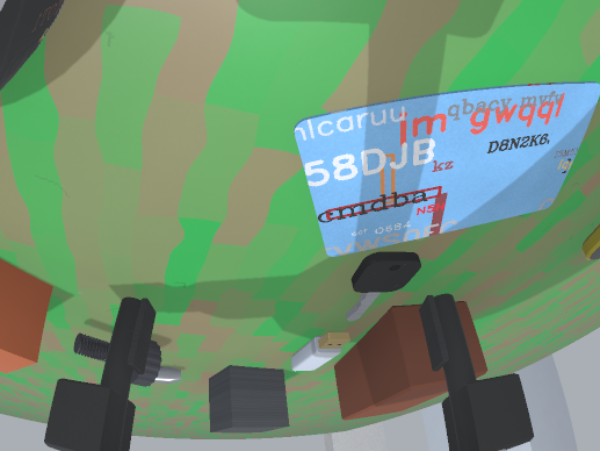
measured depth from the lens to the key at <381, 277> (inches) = 4.7
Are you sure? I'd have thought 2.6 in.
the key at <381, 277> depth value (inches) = 4.7
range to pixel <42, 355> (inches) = 6.6
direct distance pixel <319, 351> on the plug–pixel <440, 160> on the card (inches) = 4.7
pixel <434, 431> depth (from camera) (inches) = 45.3
